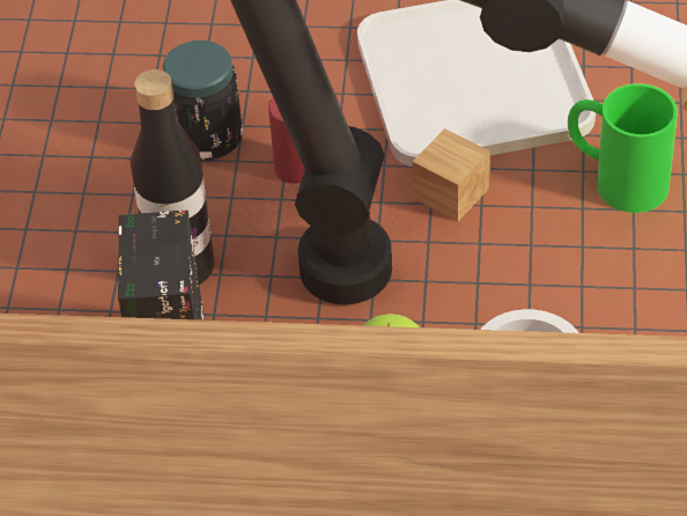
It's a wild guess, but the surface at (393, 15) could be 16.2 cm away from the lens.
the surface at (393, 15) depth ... 209.8 cm
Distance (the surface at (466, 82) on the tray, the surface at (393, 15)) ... 11.3 cm
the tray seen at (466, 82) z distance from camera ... 204.4 cm
